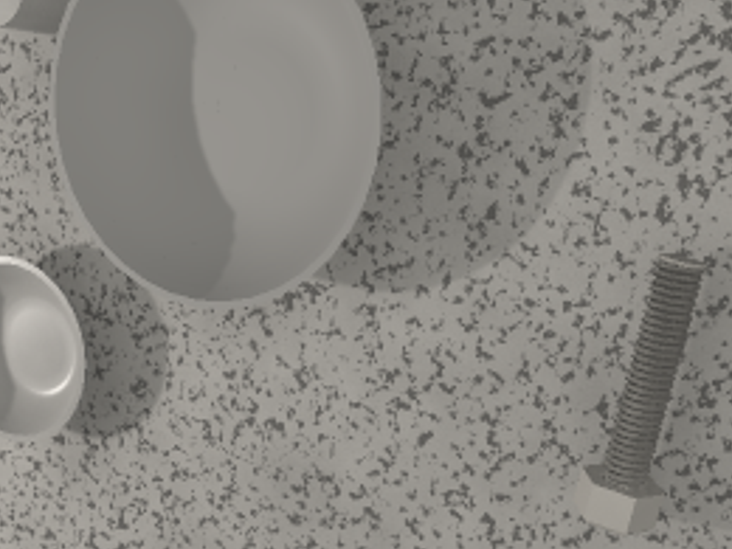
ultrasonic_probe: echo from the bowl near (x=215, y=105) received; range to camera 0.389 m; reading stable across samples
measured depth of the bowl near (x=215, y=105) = 0.389 m
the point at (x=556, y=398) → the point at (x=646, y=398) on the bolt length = 0.04 m
